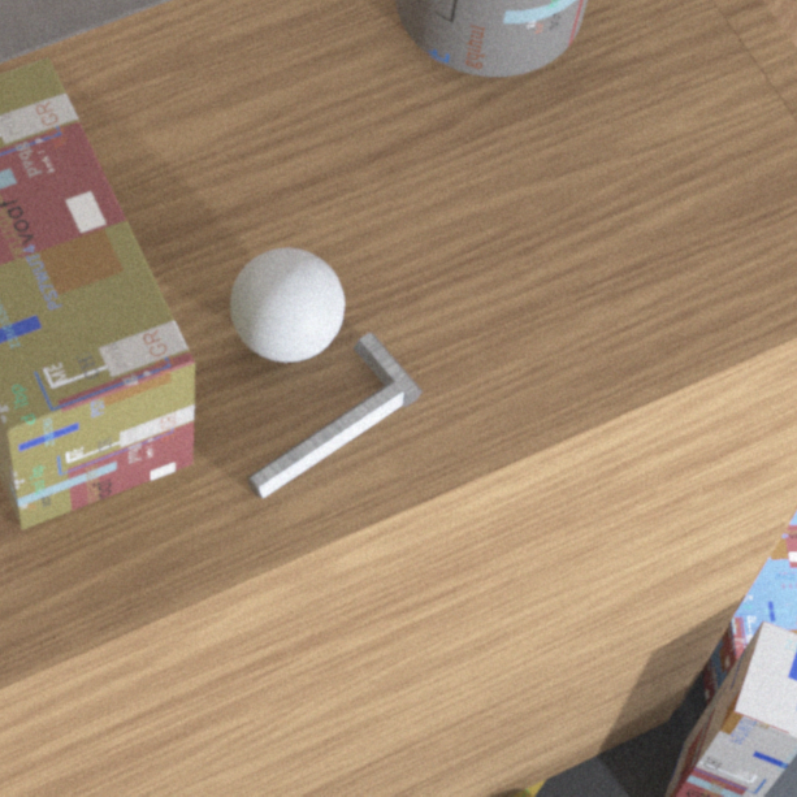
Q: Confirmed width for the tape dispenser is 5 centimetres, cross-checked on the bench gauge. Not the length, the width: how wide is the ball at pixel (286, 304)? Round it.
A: 4 centimetres
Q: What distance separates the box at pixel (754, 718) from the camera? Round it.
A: 107 centimetres
